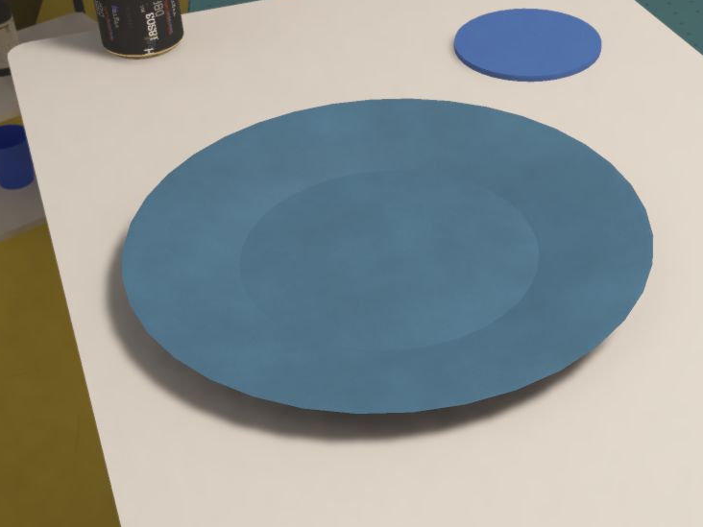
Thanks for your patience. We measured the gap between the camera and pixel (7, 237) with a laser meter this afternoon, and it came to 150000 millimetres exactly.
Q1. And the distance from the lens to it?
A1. It looks closer to 2103 millimetres, so I'd double-check that 150000 millimetres.

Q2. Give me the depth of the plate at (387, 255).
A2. 603 millimetres

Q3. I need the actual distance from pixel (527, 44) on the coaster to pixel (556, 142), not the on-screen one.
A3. 141 millimetres

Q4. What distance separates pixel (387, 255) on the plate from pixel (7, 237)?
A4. 1616 millimetres

